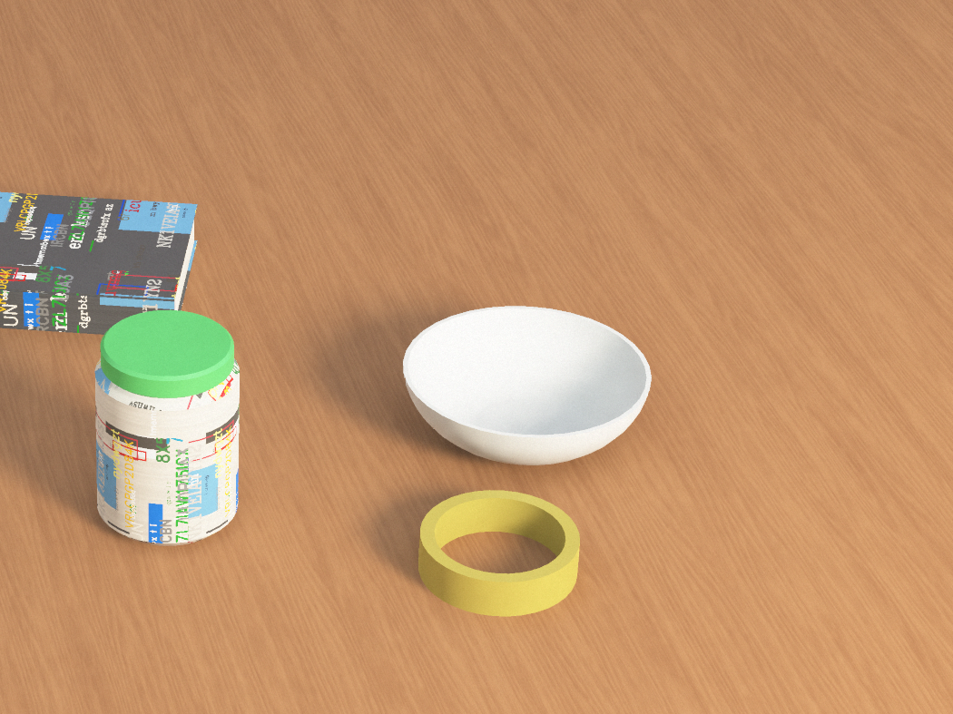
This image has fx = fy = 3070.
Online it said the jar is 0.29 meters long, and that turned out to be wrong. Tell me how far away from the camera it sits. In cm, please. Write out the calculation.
Real size: about 13.7 cm
Edge pixels: (167, 310), (167, 545)
Apparent size = 545 - 310 = 235 px
Distance = focal length * real size / apparent size = 3070 * 13.7 / 235 = 179.0 cm
